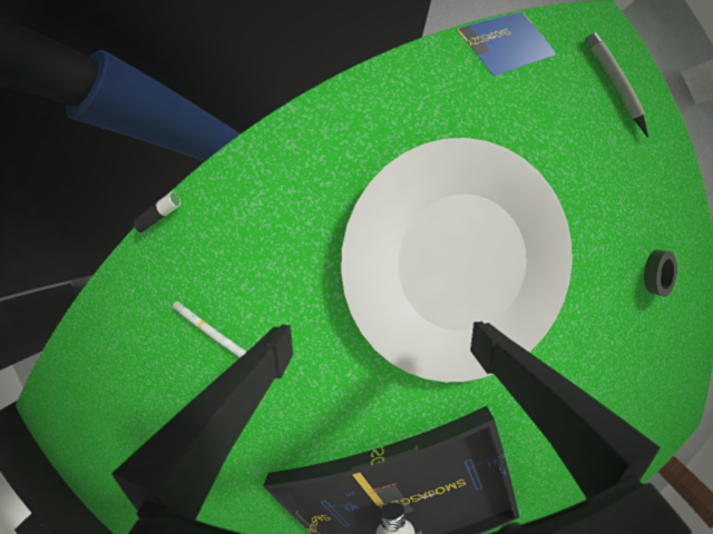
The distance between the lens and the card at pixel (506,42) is 173 mm.
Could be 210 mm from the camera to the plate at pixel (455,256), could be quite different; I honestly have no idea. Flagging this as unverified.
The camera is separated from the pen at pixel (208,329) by 216 mm.
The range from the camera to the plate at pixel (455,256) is 199 mm.
